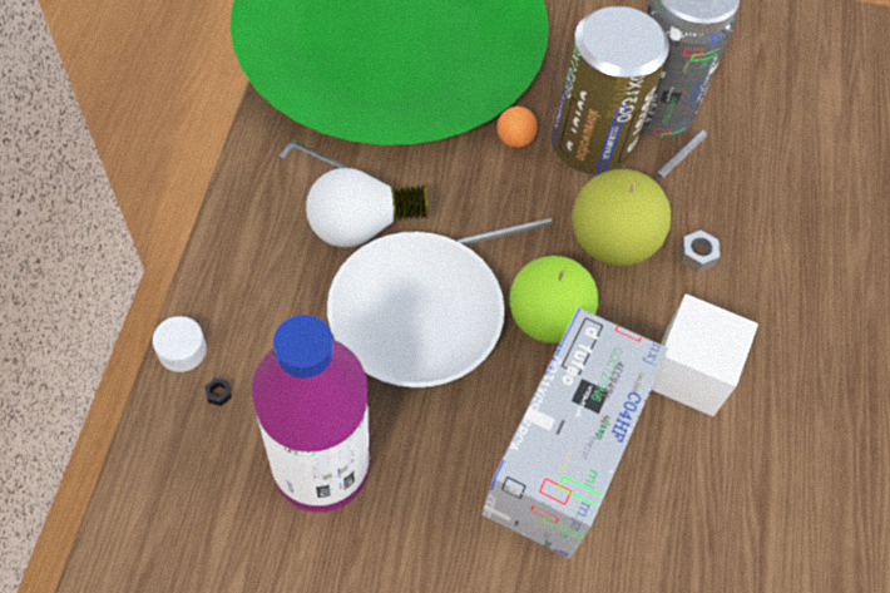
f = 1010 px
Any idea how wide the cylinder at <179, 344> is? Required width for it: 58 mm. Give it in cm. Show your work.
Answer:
Depth ≈ 69.0 cm
Opposite edges: (155, 352), (202, 336)
Apparent size = sqrt((202 - 155)^2 + (352 - 336)^2) = 50 px
True size = depth * apparent size / focal length = 69.0 * 50 / 1010 = 3.4 cm
